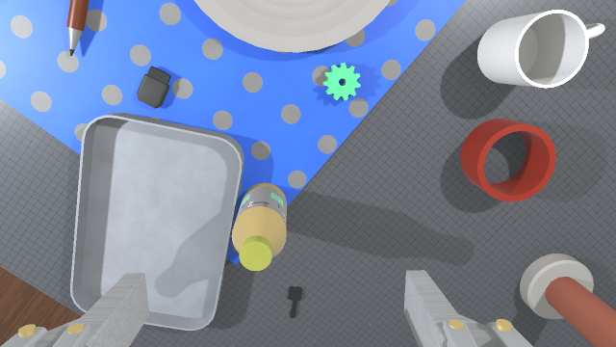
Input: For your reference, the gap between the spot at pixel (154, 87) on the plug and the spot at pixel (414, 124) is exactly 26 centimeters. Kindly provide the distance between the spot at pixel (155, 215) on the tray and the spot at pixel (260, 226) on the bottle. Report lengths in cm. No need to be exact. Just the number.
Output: 15
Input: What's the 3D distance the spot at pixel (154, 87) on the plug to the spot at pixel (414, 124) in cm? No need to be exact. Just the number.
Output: 26
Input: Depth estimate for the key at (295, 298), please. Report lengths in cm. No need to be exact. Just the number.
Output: 46
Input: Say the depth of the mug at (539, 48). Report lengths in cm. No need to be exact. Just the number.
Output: 40
